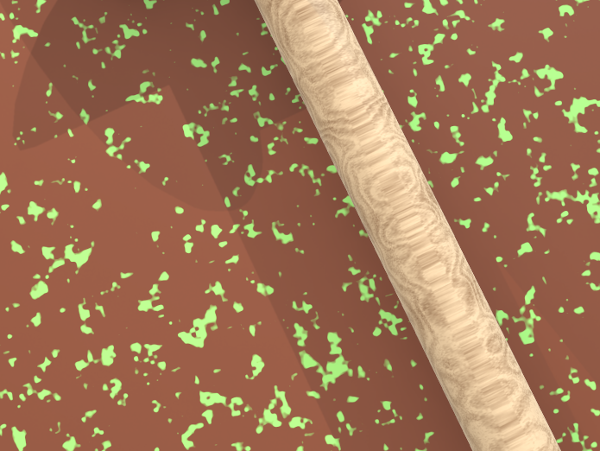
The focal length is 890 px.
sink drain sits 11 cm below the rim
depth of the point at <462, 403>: 27 cm
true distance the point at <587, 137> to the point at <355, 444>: 13 cm
